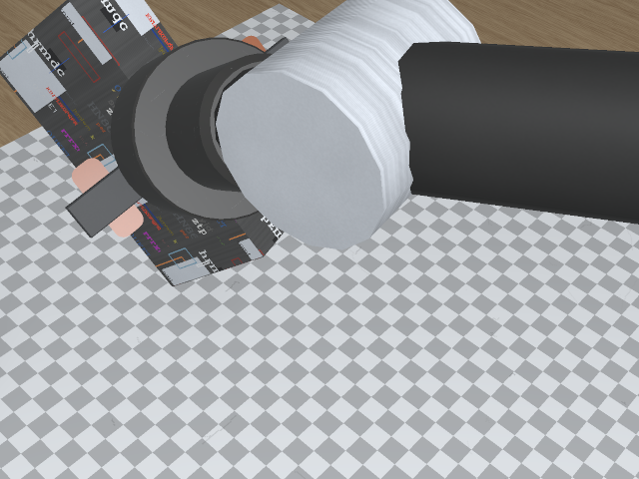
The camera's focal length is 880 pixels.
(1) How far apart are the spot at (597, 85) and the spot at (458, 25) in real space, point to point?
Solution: 0.05 metres.
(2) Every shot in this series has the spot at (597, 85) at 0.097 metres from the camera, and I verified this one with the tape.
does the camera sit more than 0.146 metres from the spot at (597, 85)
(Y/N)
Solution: N.
